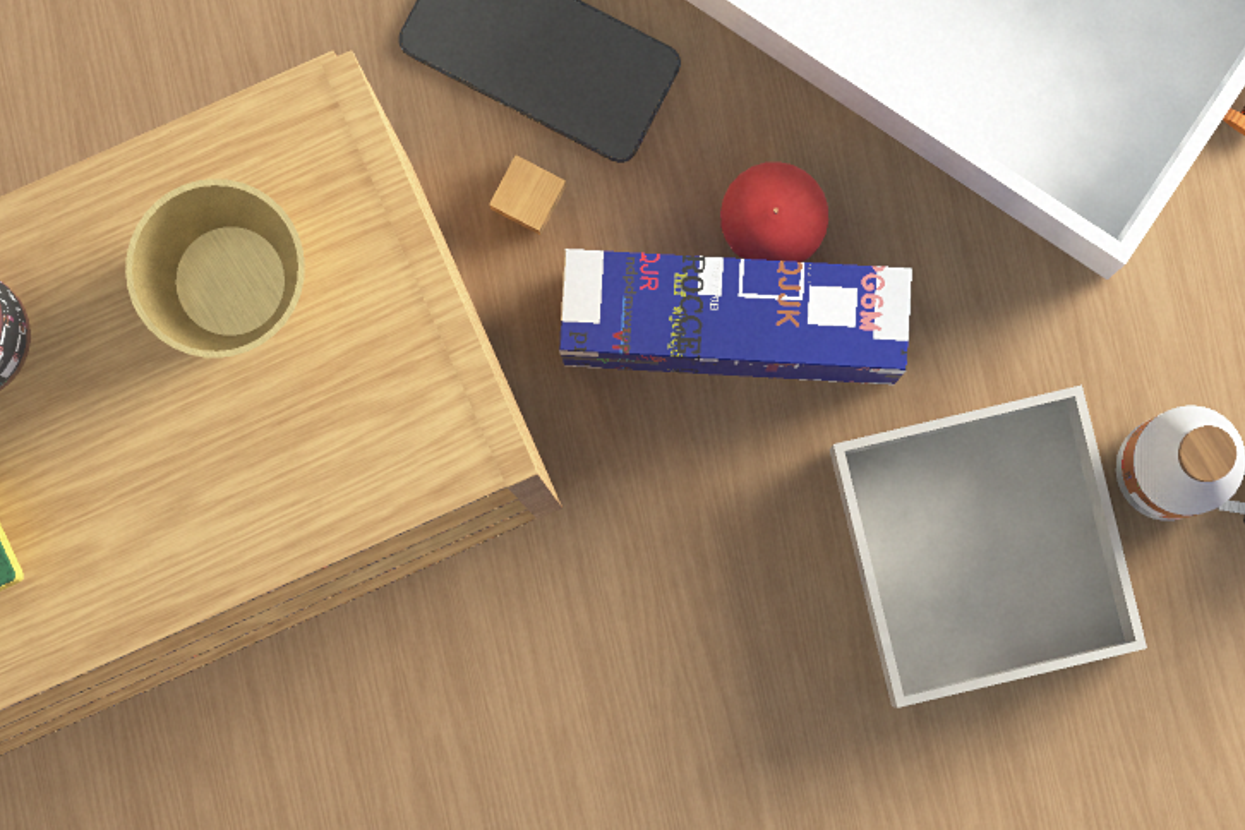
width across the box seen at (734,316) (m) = 0.06
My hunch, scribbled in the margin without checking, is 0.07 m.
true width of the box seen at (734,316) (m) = 0.06
